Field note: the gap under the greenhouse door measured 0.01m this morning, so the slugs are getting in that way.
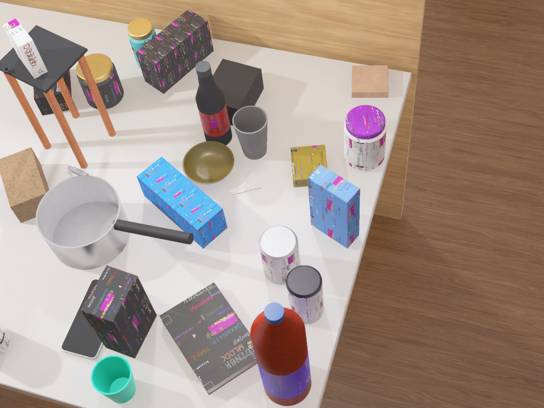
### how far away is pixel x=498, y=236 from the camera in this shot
2.33m

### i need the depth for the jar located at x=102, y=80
1.76m

